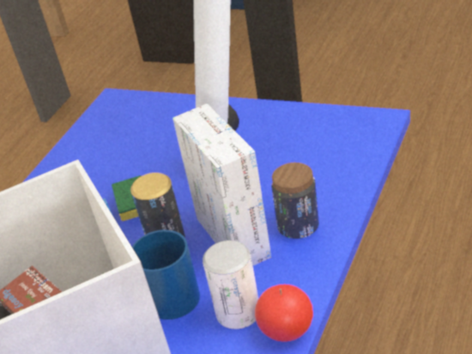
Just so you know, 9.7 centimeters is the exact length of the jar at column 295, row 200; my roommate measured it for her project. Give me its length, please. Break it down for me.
True size = 9.7 cm (given)
No estimate is needed, so the answer is 9.7 cm.
